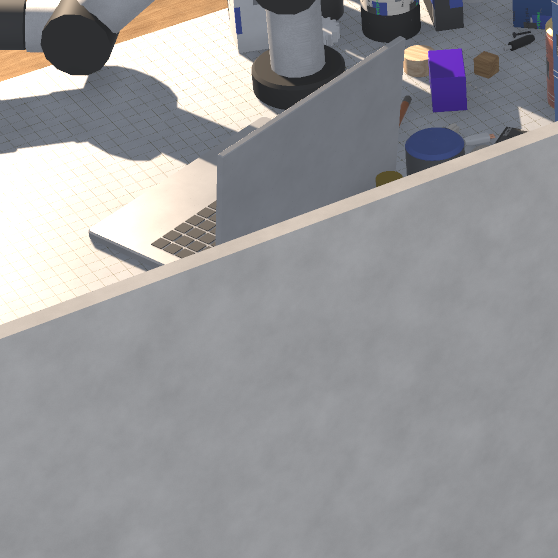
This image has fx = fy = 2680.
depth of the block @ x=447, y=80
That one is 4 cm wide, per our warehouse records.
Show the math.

Actual span = 4.0 cm (given)
Edges: (430, 81), (465, 79)
Apparent span = √((465 - 430)² + (81 - 79)²) = 35 px
Depth = focal length × actual span / apparent span = 2680 × 4.0 / 35 = 306.3 cm
